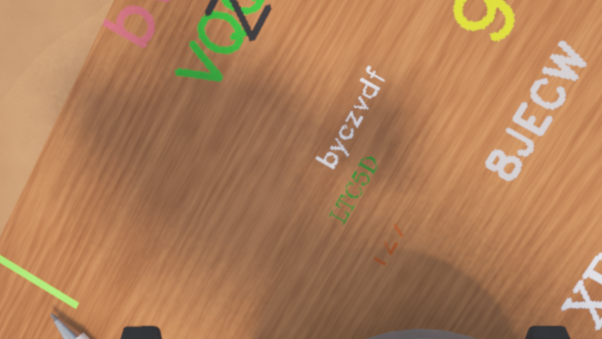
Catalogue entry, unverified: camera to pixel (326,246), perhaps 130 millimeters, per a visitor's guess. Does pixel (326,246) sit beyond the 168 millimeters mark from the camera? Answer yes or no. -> yes
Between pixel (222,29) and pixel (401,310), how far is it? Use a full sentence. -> Going straight from pixel (401,310) to pixel (222,29) covers 150 millimeters.
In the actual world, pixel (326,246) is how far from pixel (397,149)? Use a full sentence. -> The distance from pixel (326,246) to pixel (397,149) is 54 millimeters.
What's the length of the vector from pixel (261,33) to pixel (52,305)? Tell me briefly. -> Straight-line distance, pixel (261,33) to pixel (52,305): 166 millimeters.
